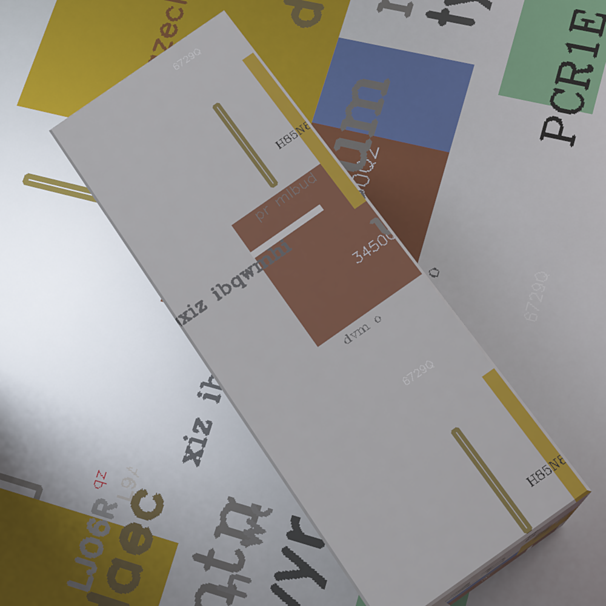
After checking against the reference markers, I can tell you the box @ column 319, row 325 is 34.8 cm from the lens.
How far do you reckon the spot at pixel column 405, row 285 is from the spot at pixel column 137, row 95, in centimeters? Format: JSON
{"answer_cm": 11.1}
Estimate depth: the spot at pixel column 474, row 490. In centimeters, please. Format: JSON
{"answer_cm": 32.8}
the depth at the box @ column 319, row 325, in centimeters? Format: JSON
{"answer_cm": 34.8}
